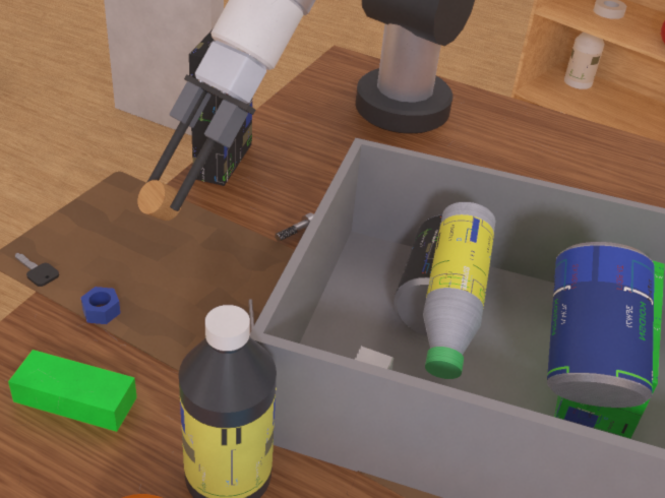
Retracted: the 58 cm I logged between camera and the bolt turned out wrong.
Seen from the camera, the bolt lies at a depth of 87.5 cm.
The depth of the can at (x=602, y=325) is 58.1 cm.
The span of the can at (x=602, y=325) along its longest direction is 12.4 cm.
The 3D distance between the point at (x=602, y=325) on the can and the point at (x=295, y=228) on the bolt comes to 37.9 cm.
